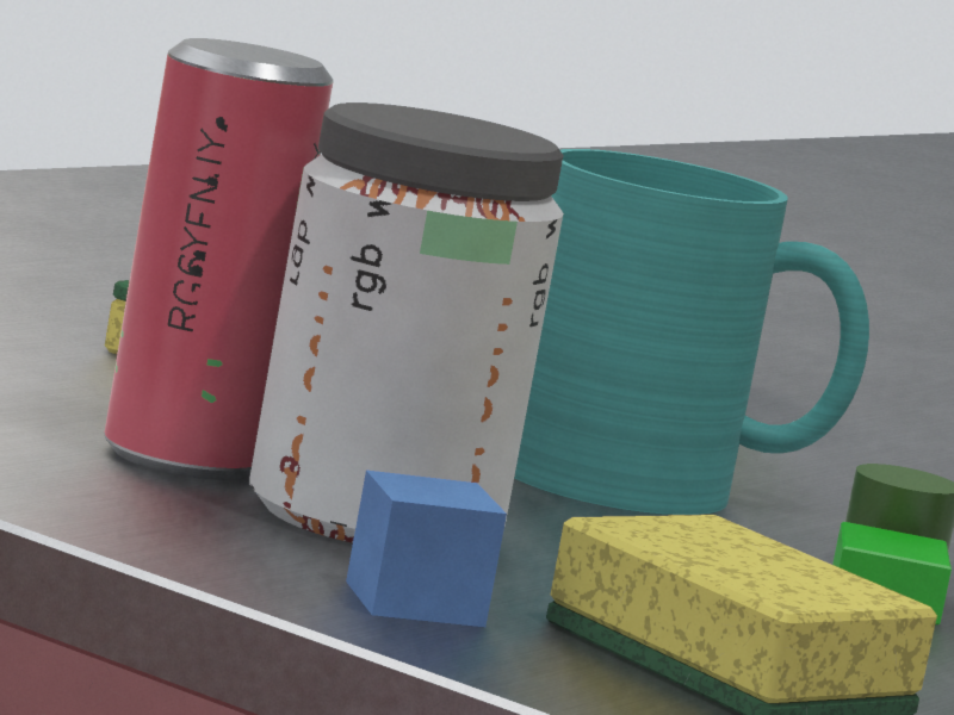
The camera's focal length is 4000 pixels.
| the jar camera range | 120 centimeters |
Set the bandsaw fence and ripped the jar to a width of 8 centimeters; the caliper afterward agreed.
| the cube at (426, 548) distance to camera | 113.6 centimeters |
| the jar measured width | 8 centimeters |
